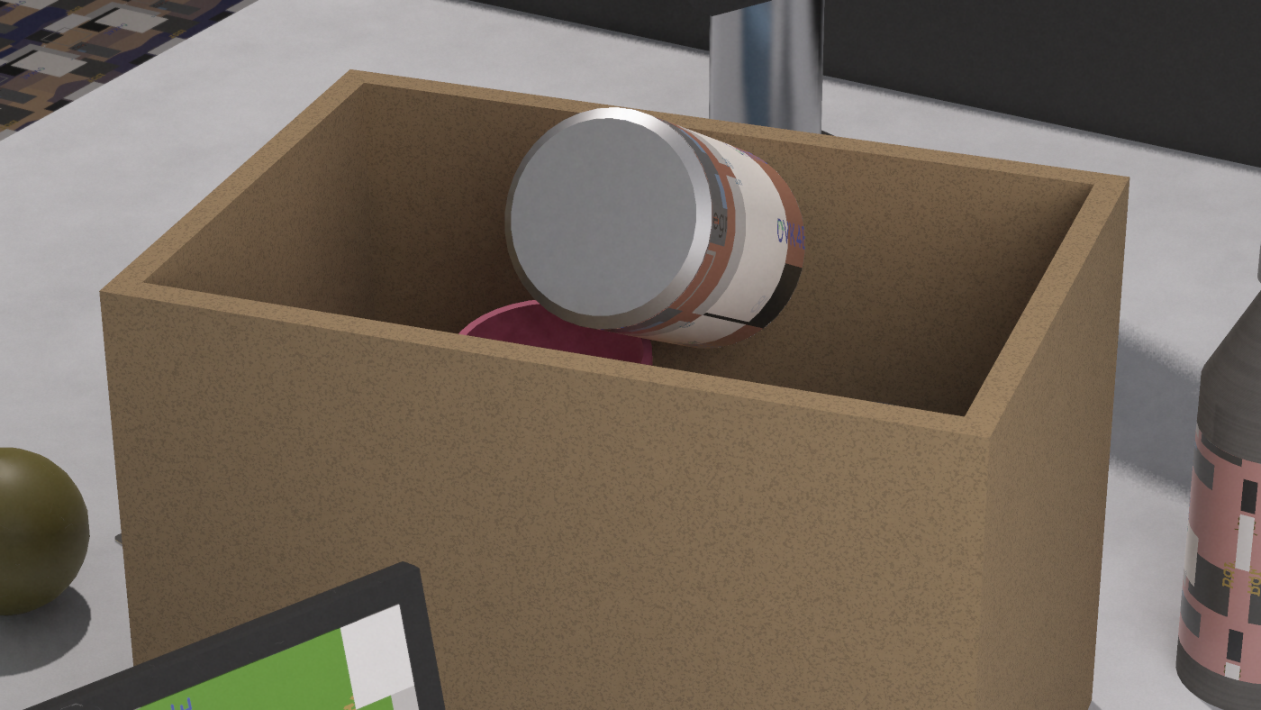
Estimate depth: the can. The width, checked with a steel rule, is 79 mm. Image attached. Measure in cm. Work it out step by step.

Actual span = 7.9 cm (as stated)
Edge pixels: (621, 333), (688, 130)
Span in the image = sqrt((688 - 621)^2 + (333 - 130)^2) = 214 px
Focal length ≈ 3230 px
Depth = focal length * actual span / span in the image = 3230 * 7.9 / 214 = 119.2 cm
